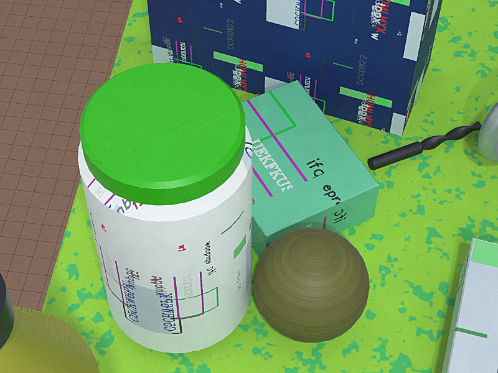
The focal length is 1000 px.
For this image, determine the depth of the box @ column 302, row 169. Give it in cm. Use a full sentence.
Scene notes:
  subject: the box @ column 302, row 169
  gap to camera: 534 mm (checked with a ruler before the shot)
The distance between the lens and the box @ column 302, row 169 is 53.4cm.
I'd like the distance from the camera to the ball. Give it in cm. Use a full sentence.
The camera sees the ball at a depth of 46.6cm.
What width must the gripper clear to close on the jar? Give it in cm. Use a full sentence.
For the jar, the width is 7.1cm.
